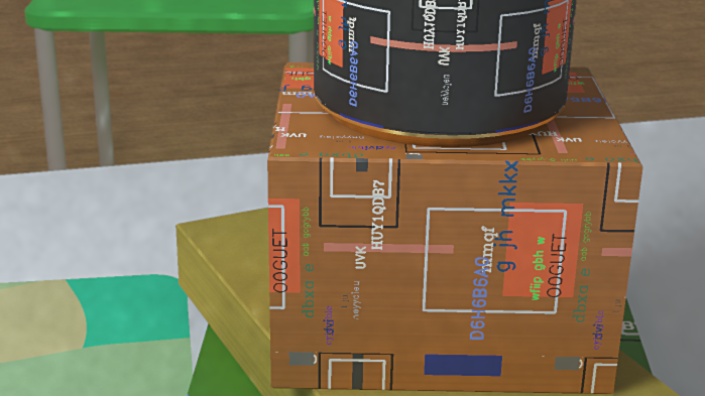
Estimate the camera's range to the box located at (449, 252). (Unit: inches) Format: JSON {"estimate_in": 13.1}
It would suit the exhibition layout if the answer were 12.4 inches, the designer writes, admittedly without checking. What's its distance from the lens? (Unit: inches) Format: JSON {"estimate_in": 13.1}
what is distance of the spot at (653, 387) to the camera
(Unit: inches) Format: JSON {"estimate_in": 14}
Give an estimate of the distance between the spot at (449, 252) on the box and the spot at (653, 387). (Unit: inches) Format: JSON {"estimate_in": 3.1}
